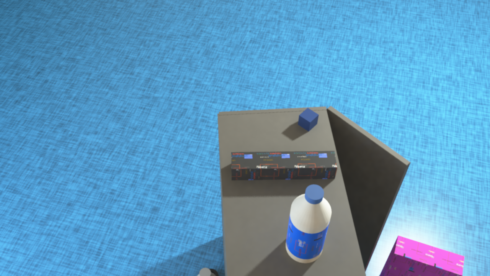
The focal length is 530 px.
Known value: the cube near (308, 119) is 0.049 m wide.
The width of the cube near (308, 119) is 0.049 m.
